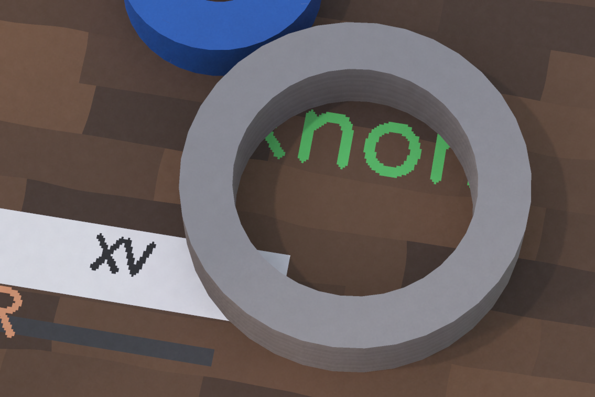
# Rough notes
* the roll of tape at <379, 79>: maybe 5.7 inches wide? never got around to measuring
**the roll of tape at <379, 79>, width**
roughly 4.3 inches

